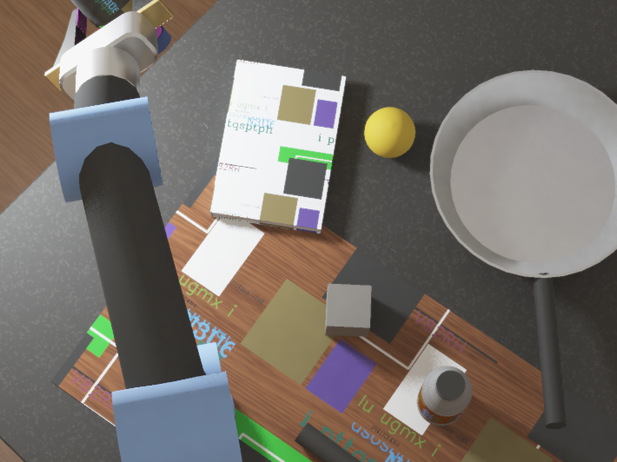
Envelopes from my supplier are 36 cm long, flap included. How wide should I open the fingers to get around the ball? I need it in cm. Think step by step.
Depth: about 192.9 cm
Opposite edges: (372, 115), (407, 150)
Apparent size = sqrt((407 - 372)^2 + (150 - 115)^2) = 49 px
Focal length: about 1740 px
True size = depth * apparent size / focal length = 192.9 * 49 / 1740 = 5.4 cm
